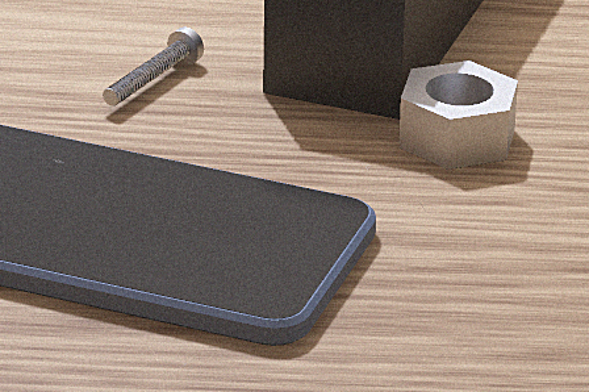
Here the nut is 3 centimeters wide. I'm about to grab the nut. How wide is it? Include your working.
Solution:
Real span ≈ 3.0 cm (as stated)
There's nothing to calculate: the width is 3.0 cm.
